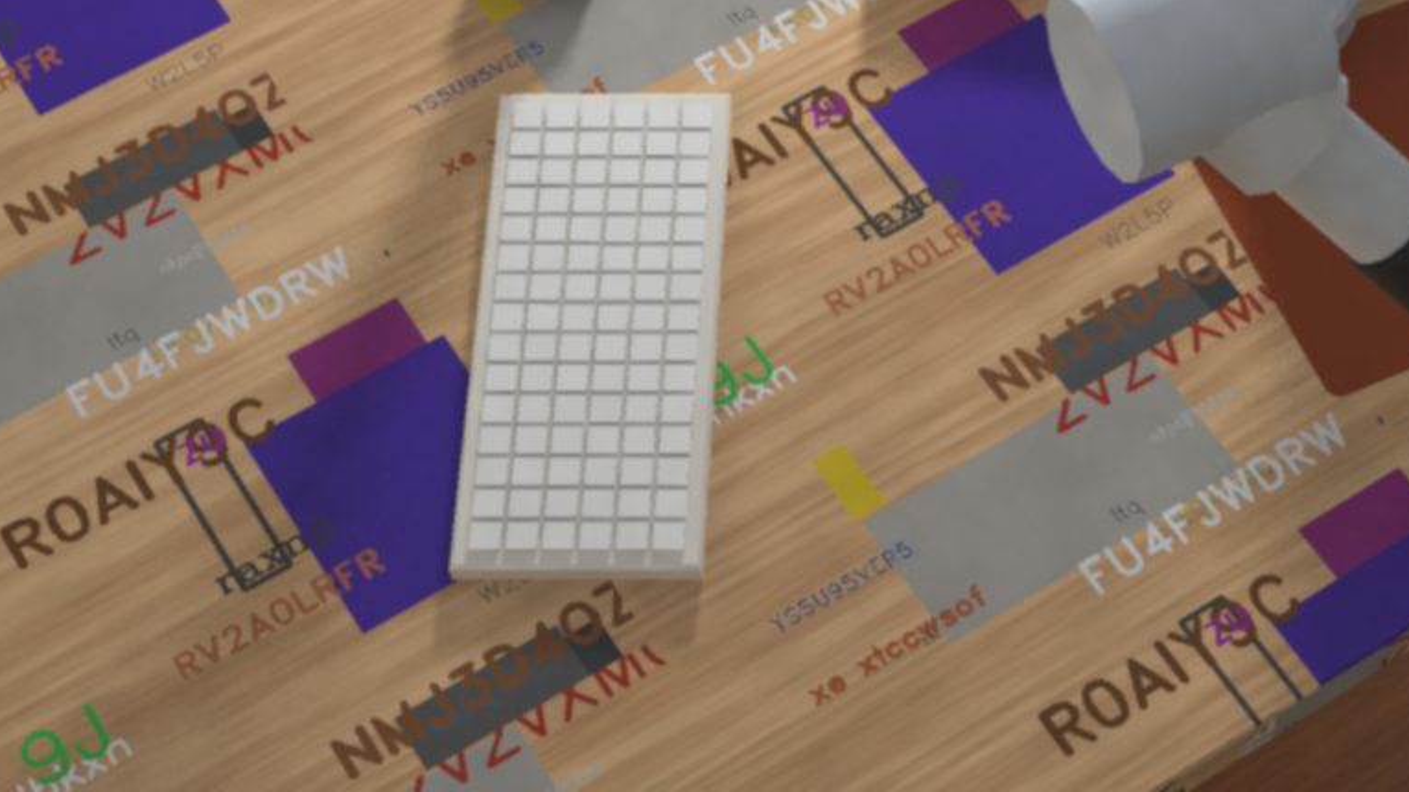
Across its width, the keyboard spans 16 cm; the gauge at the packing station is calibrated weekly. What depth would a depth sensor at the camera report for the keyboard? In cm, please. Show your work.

Actual span = 16.0 cm (from the question)
Edges: (475, 330), (716, 344)
Span in pixels = sqrt((716 - 475)**2 + (344 - 330)**2) = 241 px
Focal length ~ 3510 px
Distance from the camera = focal length * actual span / span in pixels = 3510 * 16.0 / 241 = 233.0 cm
